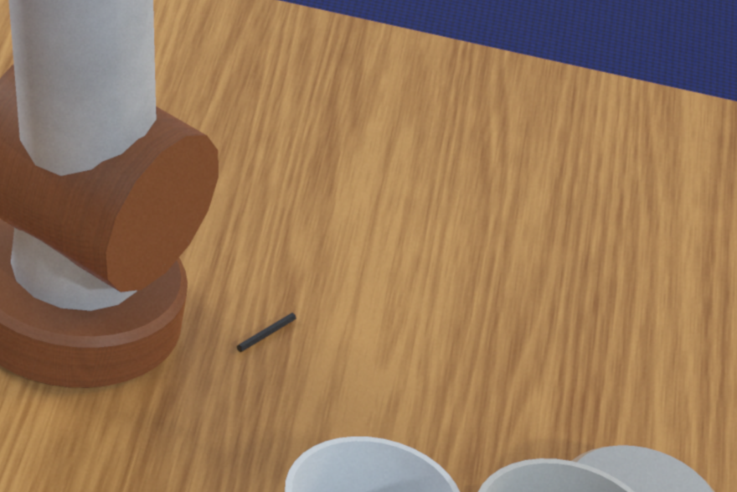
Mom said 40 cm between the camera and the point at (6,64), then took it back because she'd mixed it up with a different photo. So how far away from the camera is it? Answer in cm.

It's about 151.7 cm away.

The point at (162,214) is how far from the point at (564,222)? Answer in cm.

~31.3 cm

